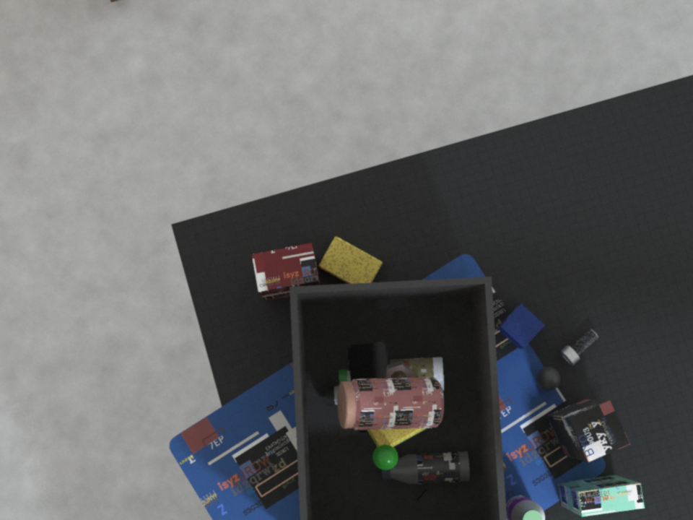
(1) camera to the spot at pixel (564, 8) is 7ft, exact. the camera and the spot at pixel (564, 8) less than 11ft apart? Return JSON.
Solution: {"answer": true}
